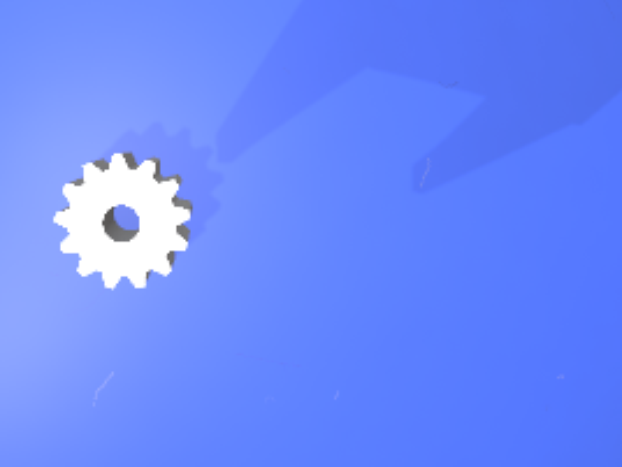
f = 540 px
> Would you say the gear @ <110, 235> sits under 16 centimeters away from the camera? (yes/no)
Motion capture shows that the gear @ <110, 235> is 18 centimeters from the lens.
no
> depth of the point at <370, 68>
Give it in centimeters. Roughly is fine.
21 centimeters
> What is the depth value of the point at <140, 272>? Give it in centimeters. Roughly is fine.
18 centimeters
